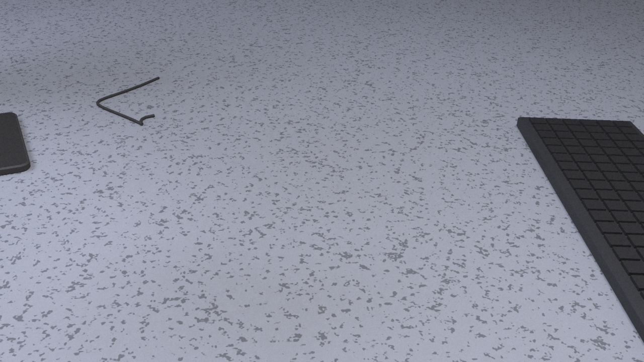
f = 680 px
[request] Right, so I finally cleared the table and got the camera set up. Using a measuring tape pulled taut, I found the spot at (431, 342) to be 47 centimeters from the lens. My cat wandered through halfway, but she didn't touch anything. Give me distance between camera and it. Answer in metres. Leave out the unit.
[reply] 0.47
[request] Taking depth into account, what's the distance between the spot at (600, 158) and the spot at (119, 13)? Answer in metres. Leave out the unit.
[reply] 0.865
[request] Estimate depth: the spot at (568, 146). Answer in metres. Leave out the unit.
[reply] 0.729
